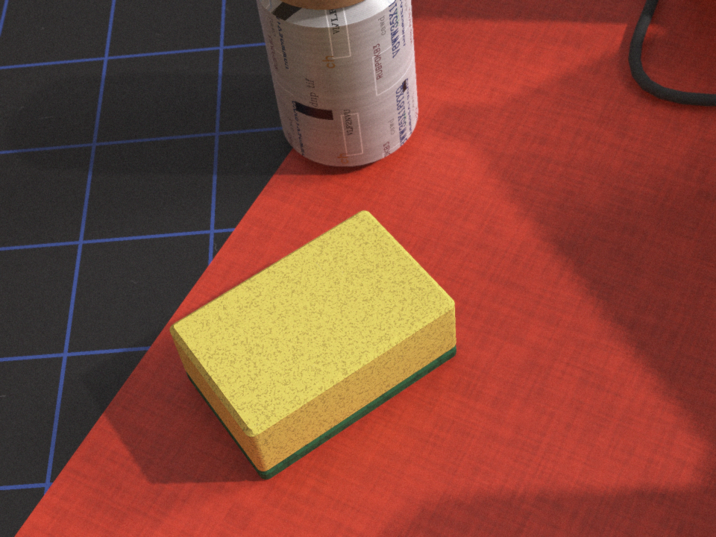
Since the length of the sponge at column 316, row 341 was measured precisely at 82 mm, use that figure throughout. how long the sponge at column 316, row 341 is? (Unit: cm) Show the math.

Actual span ≈ 8.2 cm (as stated)
So the length is 8.2 cm.
